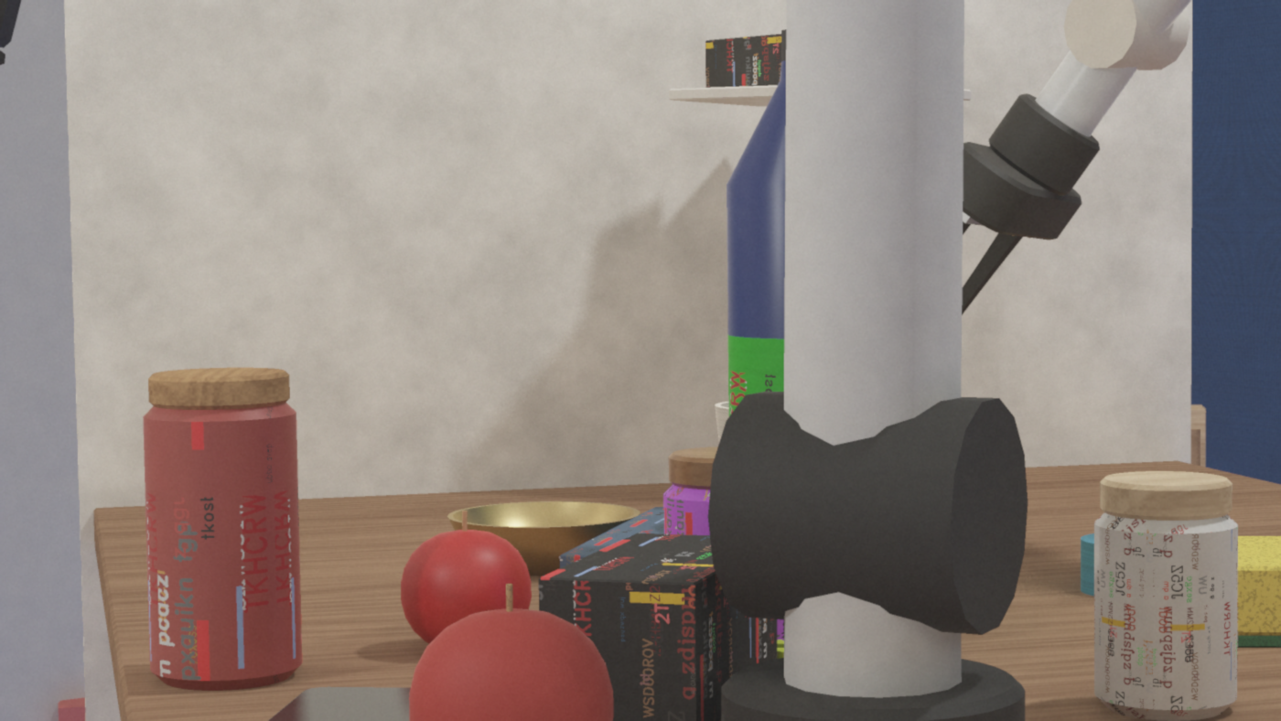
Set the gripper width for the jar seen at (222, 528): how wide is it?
Maybe 0.07 m.
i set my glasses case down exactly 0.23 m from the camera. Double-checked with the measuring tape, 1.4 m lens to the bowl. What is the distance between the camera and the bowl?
The answer is 1.4 m.
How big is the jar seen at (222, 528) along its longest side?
0.149 m.
